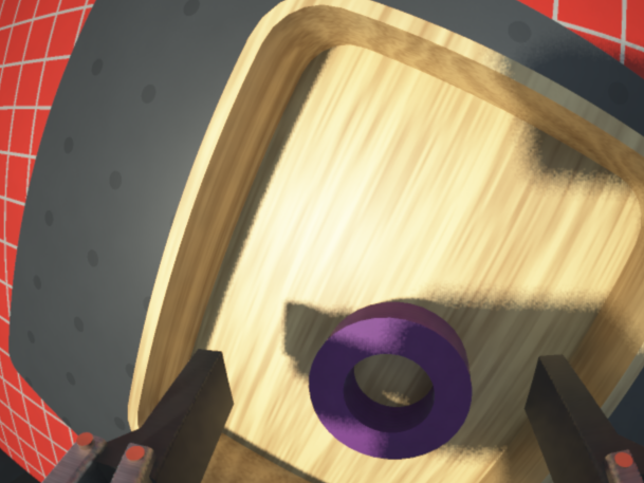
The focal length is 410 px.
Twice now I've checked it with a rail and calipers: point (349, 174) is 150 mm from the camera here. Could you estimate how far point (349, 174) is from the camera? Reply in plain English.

It's 150 mm.

